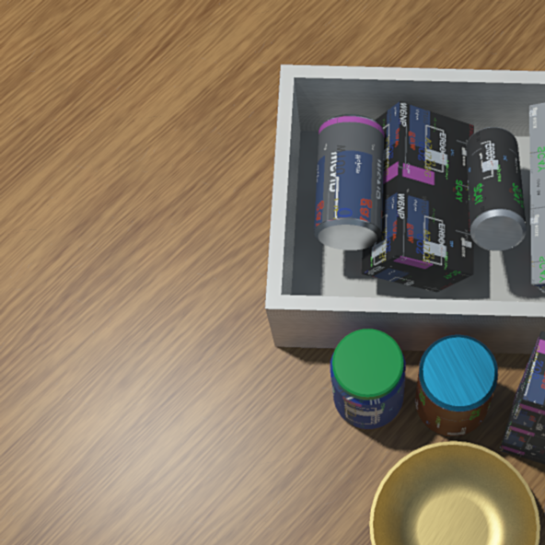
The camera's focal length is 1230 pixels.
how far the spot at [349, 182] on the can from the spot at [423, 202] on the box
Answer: Going straight from the spot at [349, 182] on the can to the spot at [423, 202] on the box covers 8.2 centimeters.
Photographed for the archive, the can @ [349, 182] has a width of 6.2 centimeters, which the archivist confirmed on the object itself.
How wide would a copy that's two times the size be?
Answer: That would be 12.4 centimeters.
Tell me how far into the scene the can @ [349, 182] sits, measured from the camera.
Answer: The distance from the camera to the can @ [349, 182] is 115.5 centimeters.
